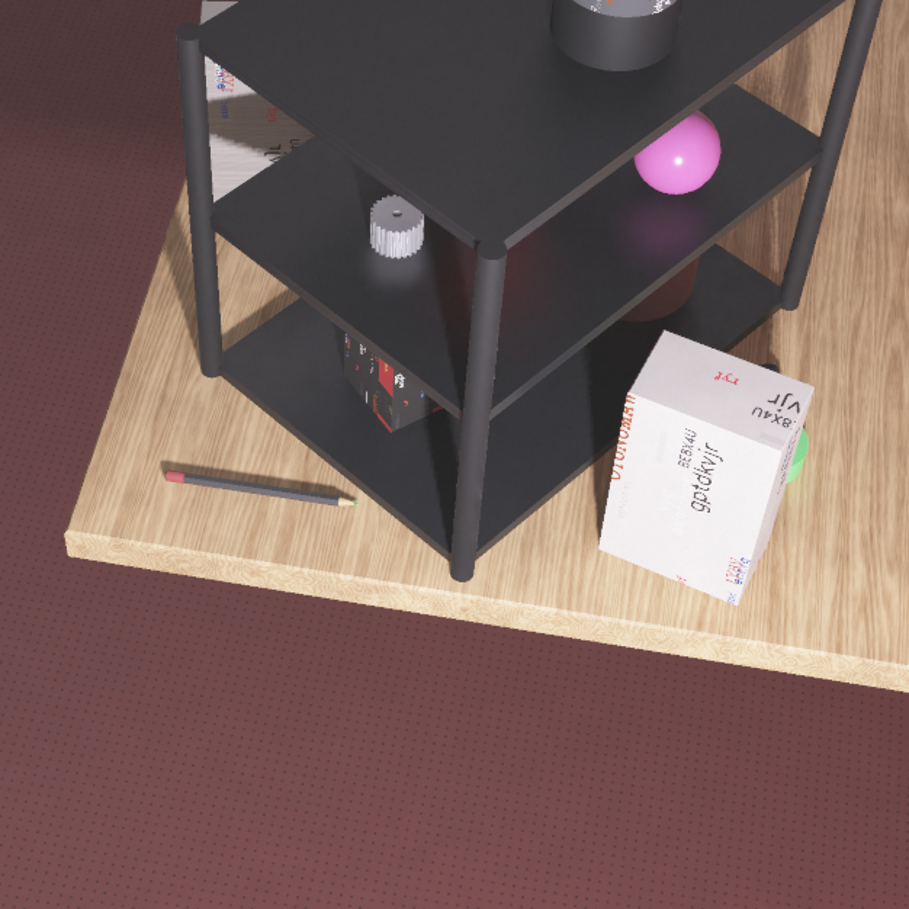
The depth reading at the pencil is 1.4 metres.
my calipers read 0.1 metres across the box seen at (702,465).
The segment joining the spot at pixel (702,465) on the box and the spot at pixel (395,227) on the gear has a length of 0.2 metres.
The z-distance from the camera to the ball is 1.2 metres.
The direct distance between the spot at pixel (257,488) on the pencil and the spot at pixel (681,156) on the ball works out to 0.3 metres.
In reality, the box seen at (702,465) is 0.1 metres wide.
